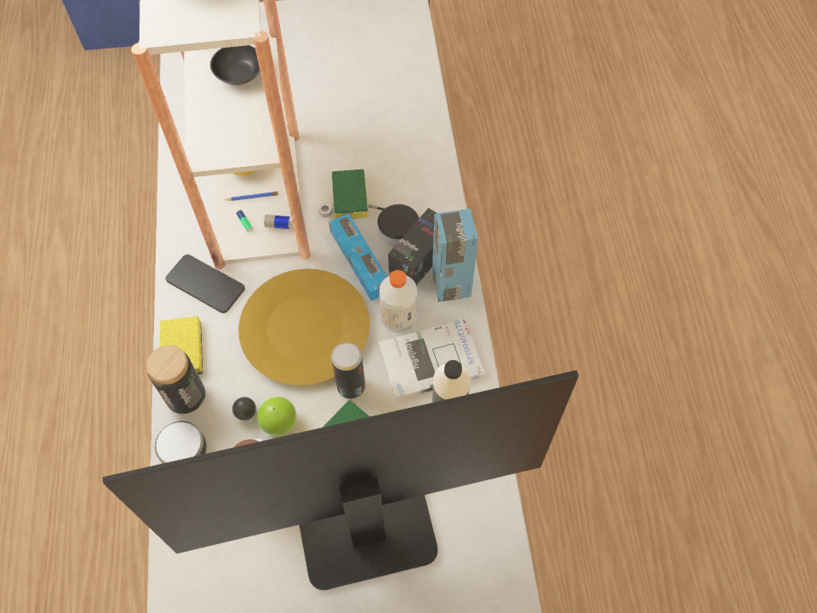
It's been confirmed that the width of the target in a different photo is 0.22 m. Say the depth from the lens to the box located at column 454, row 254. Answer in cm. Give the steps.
True span ≈ 7.6 cm
Edges: (433, 254), (475, 256)
Span in pixels = √((475 − 433)² + (256 − 254)²) = 42 px
Focal length ≈ 860 px
Distance = focal length × true span / span in pixels = 860 × 7.6 / 42 = 155.6 cm
